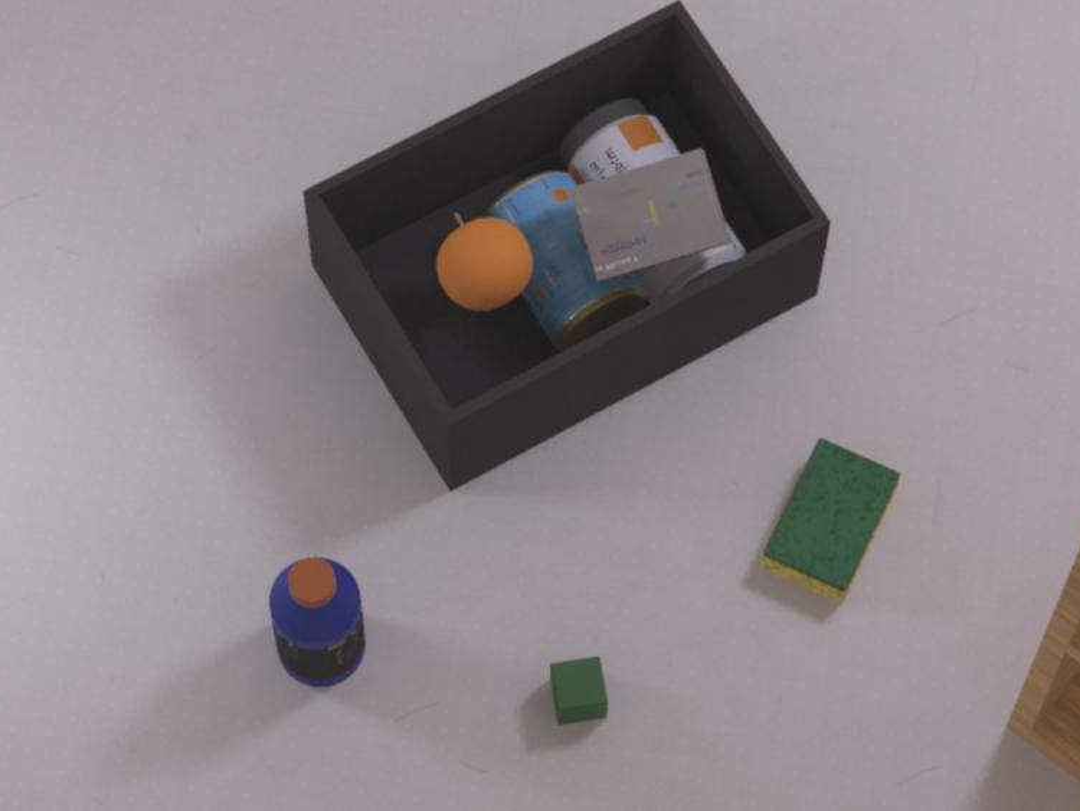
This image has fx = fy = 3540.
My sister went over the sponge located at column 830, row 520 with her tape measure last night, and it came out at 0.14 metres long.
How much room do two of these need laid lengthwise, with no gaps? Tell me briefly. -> That would be 0.28 metres.
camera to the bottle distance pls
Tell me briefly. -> That's 3.17 metres.
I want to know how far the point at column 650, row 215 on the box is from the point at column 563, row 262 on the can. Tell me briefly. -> It comes to 0.11 metres.
